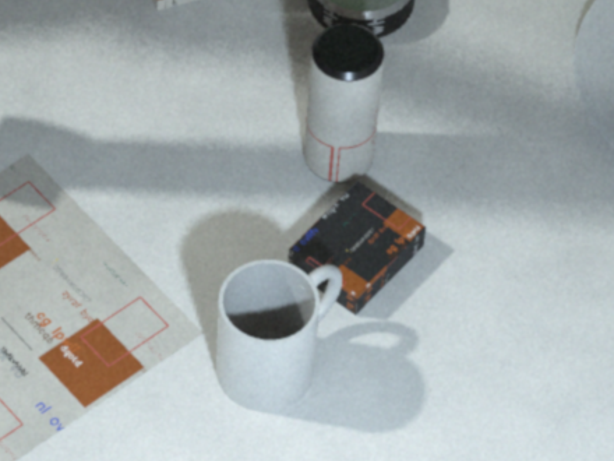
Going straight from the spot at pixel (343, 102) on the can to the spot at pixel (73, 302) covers 25 cm.
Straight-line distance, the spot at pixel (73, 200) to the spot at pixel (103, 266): 6 cm.
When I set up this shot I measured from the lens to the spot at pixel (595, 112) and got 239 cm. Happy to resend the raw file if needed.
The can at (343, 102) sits 228 cm from the camera.
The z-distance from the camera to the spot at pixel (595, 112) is 239 cm.
